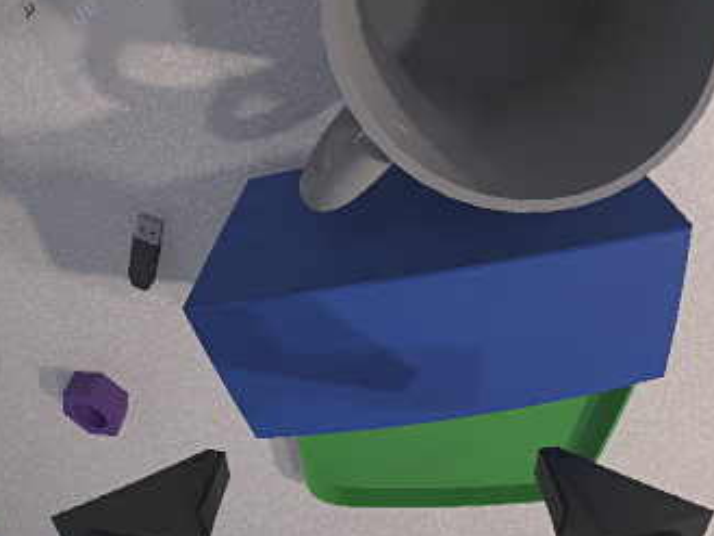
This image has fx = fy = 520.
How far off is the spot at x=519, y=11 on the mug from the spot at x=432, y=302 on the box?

Looks like 10.9 cm.

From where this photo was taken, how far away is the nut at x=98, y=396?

27.8 cm or so.

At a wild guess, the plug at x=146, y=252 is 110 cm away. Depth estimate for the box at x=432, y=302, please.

13.2 cm or so.

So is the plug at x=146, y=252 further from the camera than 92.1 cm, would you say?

No

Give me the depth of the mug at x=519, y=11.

The camera is 16 cm from the mug at x=519, y=11.

